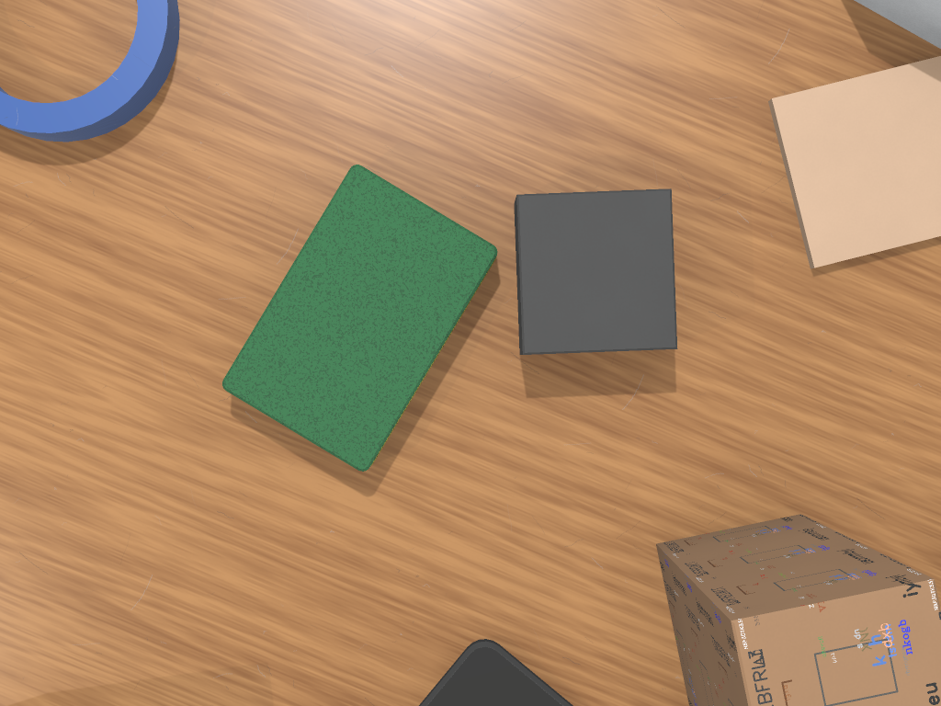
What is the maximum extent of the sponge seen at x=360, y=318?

0.108 m.

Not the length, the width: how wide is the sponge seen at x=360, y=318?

0.07 m.

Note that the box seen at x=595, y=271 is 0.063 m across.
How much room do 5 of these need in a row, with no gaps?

0.315 m.

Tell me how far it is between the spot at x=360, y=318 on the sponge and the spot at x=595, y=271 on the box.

0.098 m.

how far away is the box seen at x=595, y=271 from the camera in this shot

0.565 m.

